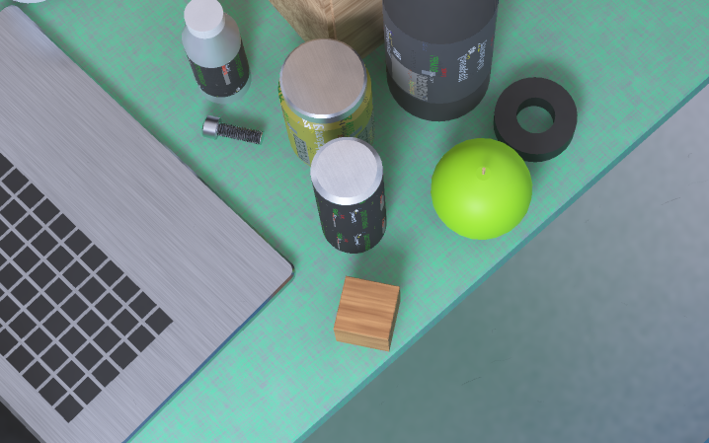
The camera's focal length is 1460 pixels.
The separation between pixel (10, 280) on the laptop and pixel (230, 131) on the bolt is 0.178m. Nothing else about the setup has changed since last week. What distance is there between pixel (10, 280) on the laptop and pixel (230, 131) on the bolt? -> 0.178m.
